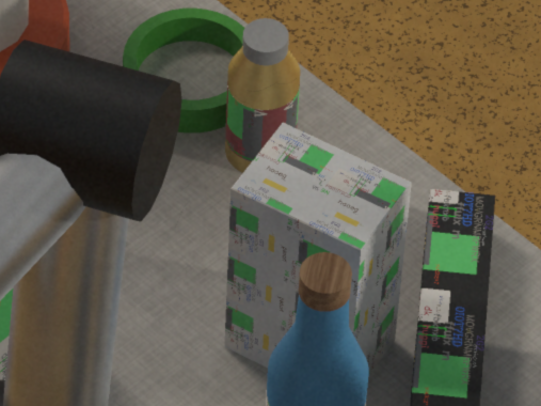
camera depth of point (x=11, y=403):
1.85 metres
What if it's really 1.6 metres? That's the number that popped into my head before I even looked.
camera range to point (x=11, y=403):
1.85 metres
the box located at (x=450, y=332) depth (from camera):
2.13 metres
